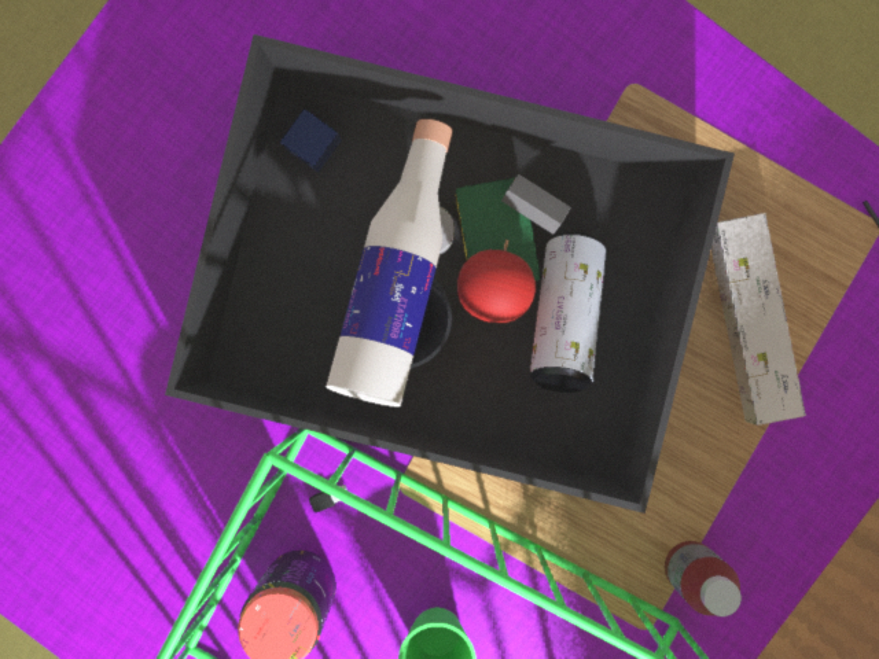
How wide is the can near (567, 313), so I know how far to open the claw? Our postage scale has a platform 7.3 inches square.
2 inches

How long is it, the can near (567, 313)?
5.5 inches

